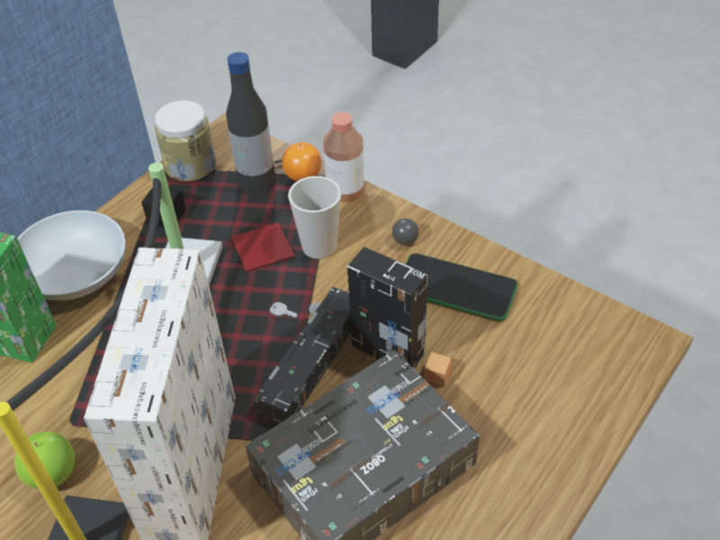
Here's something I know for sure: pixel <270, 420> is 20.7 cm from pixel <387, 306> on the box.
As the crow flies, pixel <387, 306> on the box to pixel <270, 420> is 20.7 cm.
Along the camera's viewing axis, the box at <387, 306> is 108.5 cm out.
